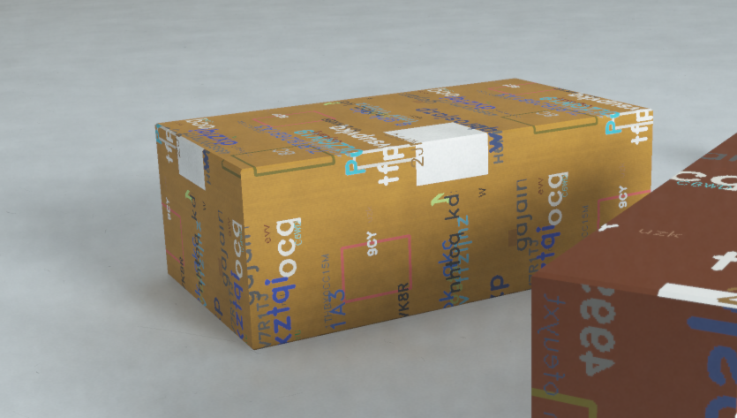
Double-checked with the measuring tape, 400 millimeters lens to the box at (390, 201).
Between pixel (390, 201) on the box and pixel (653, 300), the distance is 207 millimeters.
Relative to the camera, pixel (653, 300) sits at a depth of 198 millimeters.
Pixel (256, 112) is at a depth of 466 millimeters.
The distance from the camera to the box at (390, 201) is 400 millimeters.
